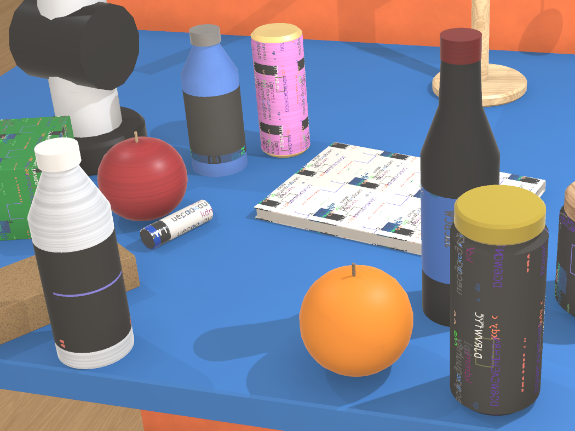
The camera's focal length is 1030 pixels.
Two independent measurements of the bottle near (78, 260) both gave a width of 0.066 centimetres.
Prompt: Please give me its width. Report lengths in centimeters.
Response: That 0.066 centimetres doesn't fit this picture. I'd estimate 5.7 centimetres.

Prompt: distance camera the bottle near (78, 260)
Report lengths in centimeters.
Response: 74 centimetres

